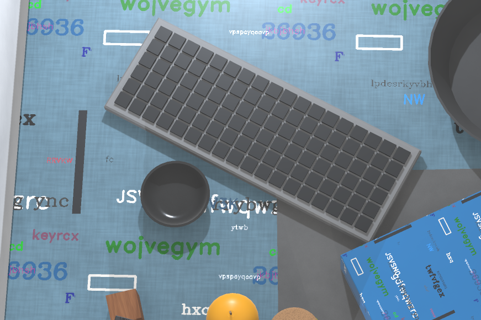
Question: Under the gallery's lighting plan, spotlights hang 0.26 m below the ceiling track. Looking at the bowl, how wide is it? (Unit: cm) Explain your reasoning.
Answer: Depth ≈ 189.2 cm
Opposite edges: (140, 194), (209, 194)
Apparent size = 209 - 140 = 69 px
Focal length ≈ 1620 px
Physical size = depth · apparent size / focal length = 189.2 · 69 / 1620 = 8.1 cm
